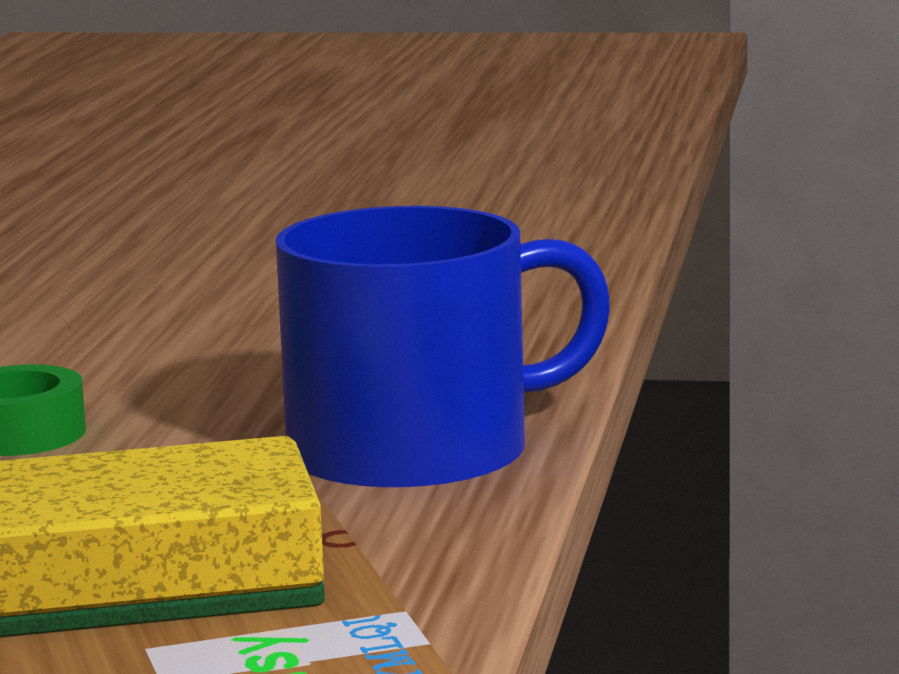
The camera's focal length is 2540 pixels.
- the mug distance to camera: 840 millimetres
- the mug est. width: 118 millimetres
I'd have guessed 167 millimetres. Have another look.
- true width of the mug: 118 millimetres
